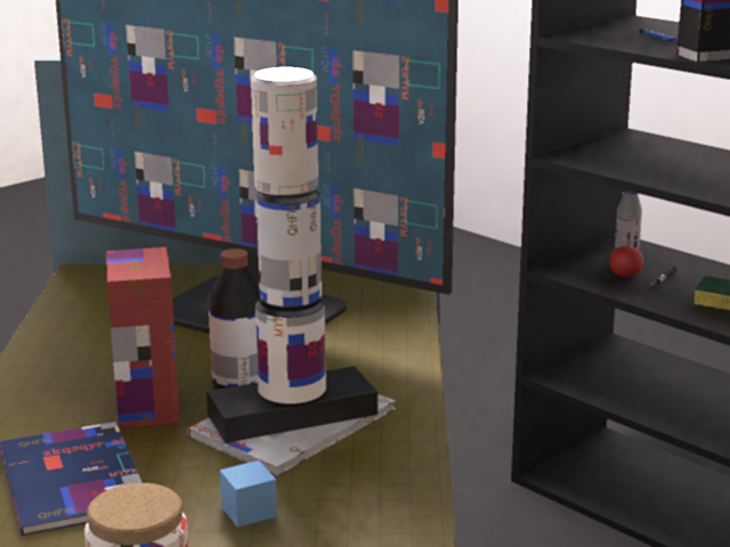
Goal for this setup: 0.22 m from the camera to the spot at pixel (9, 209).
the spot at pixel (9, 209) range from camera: 4.3 m
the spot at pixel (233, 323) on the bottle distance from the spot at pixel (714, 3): 1.05 m
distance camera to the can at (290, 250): 1.36 m
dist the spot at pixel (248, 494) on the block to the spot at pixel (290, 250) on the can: 0.26 m
